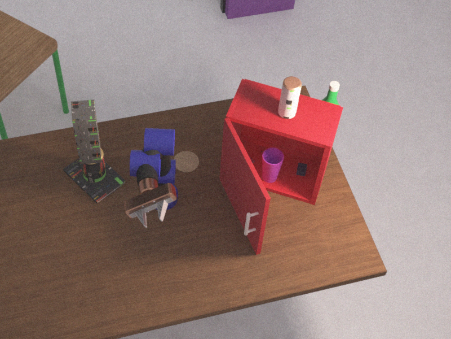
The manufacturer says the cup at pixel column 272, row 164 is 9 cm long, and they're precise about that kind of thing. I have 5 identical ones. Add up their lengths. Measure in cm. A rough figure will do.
45 cm.

